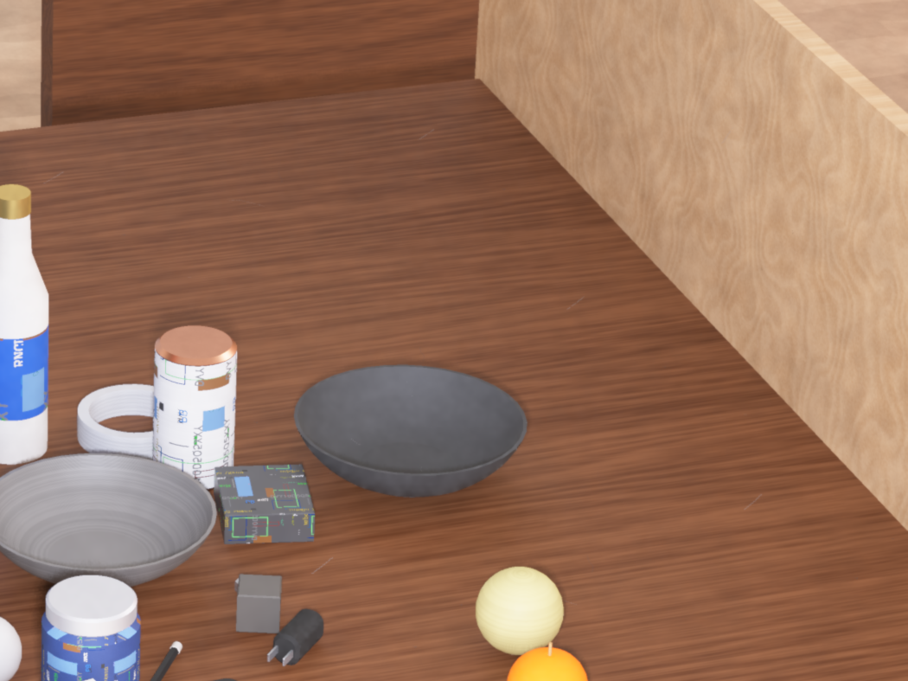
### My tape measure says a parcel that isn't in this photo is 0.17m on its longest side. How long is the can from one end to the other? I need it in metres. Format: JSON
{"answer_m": 0.12}

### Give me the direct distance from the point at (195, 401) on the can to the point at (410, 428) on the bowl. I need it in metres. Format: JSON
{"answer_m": 0.22}

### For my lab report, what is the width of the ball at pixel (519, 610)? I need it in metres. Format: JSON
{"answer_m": 0.07}

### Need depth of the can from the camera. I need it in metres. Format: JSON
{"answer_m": 3.33}

